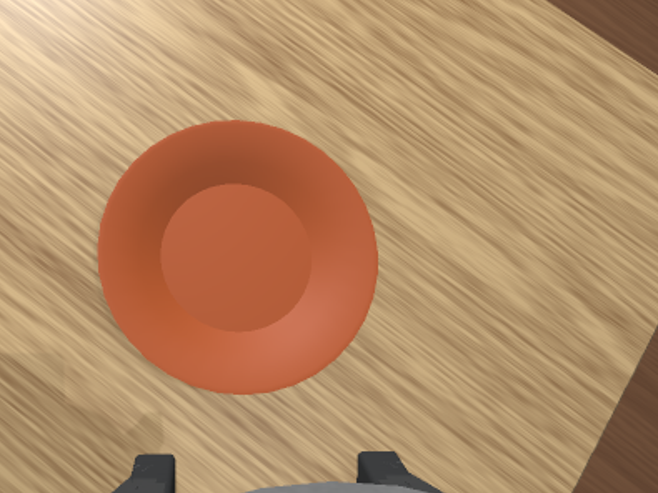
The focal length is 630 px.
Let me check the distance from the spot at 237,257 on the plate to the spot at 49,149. That's roughly 5 in.
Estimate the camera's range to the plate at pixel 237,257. Around 13.9 in.
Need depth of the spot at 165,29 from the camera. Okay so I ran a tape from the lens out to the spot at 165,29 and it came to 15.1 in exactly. It's 15.1 in away.
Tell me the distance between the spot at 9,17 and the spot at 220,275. It comes to 8.2 in.
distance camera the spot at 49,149 The depth is 13.5 in.
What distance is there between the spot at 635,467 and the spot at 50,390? I get 41.3 in.
